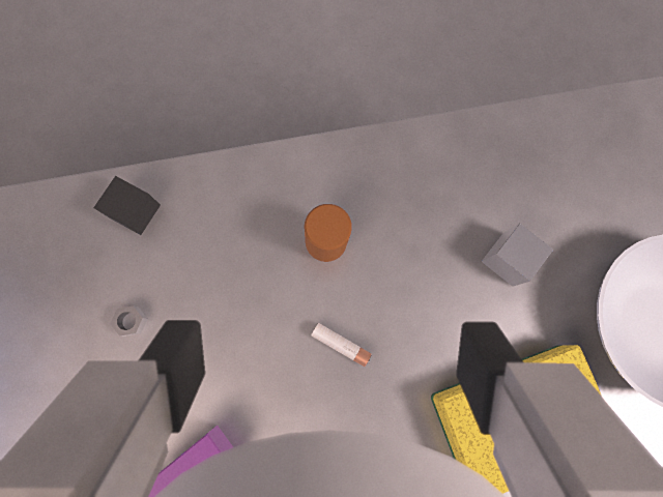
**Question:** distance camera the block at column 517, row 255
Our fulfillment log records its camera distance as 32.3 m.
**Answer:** That 32.3 m doesn't fit this picture. I'd estimate 32.3 centimeters.

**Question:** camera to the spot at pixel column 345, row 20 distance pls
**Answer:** 126.8 centimeters.

